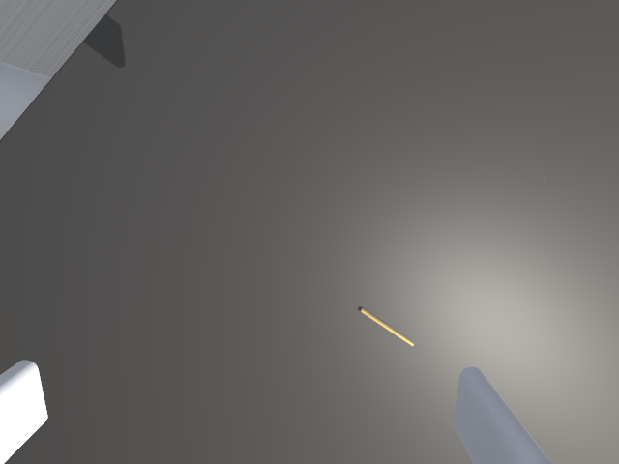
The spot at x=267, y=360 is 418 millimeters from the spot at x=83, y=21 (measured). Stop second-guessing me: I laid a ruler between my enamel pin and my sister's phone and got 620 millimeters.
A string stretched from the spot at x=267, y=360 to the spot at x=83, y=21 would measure 418 millimeters.
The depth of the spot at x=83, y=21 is 367 millimeters.
